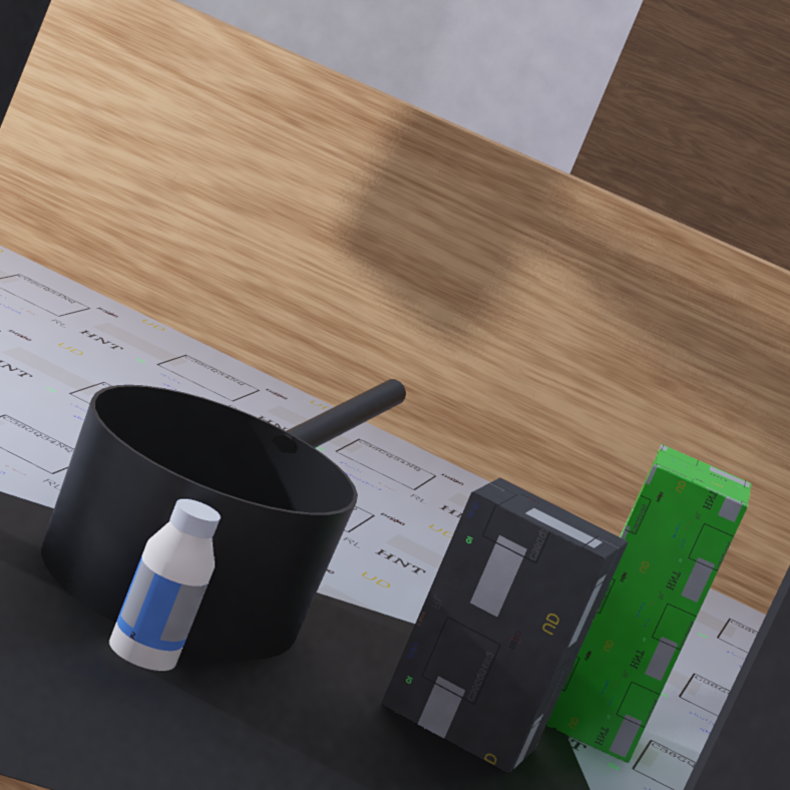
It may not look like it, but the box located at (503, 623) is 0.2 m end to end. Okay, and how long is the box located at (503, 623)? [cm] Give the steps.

Physical size ≈ 20.0 cm (your figure)
So the length is 20.0 cm.
